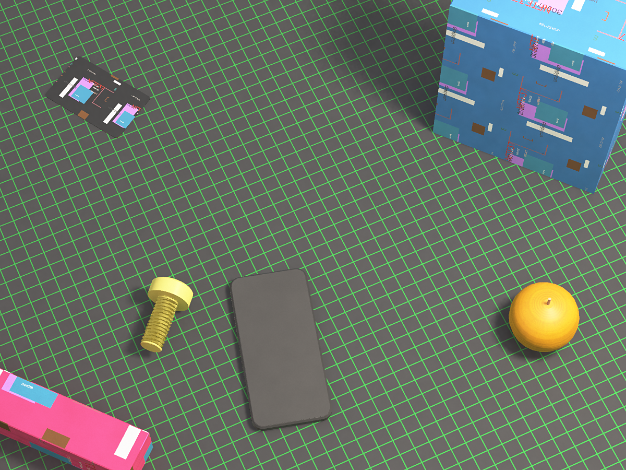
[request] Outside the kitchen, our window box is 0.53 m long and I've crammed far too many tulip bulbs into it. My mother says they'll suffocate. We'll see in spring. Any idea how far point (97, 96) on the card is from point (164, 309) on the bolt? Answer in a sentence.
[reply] The segment joining point (97, 96) on the card and point (164, 309) on the bolt has a length of 0.25 m.
